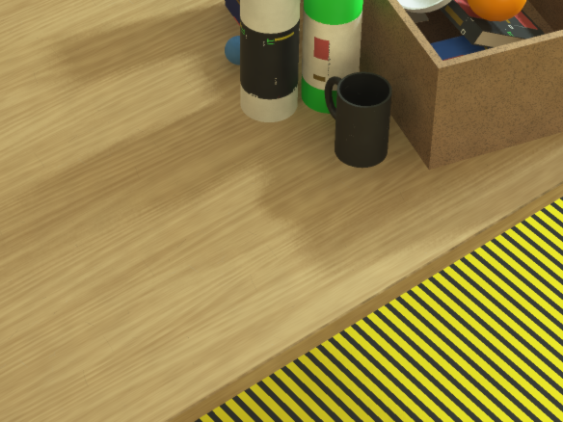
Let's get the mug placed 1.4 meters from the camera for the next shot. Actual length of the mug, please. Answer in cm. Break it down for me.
Distance from the camera ~ 221.3 cm
Opposite edges: (358, 72), (358, 167)
Span in pixels = 167 - 72 = 95 px
Focal length ~ 1730 px
True span = distance from the camera * span in pixels / focal length = 221.3 * 95 / 1730 = 12.2 cm
